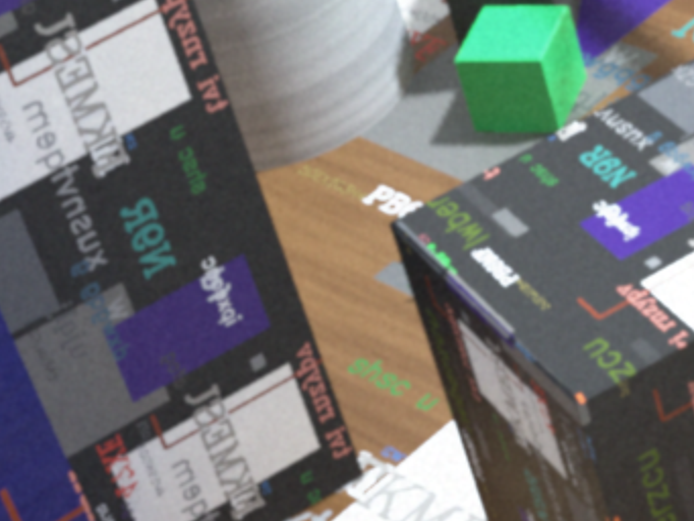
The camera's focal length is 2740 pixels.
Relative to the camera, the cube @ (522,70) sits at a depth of 70cm.
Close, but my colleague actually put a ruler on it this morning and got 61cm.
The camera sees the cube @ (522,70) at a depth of 61cm.
